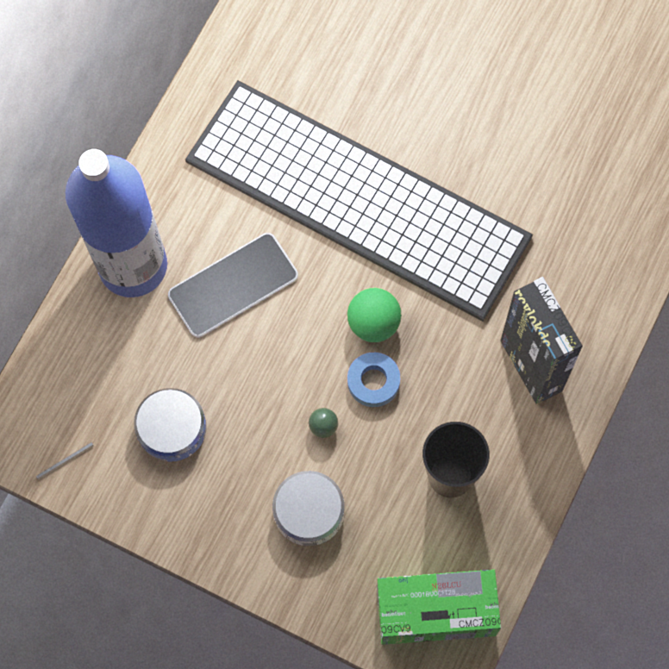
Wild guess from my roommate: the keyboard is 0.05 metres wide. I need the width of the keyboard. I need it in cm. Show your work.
Distance ≈ 200.2 cm
Opposite edges: (335, 241), (381, 155)
Span in pixels = √((381 − 335)² + (241 − 155)²) = 98 px
Focal length ≈ 1580 px
Physical span = distance × span in pixels / focal length = 200.2 × 98 / 1580 = 12.4 cm
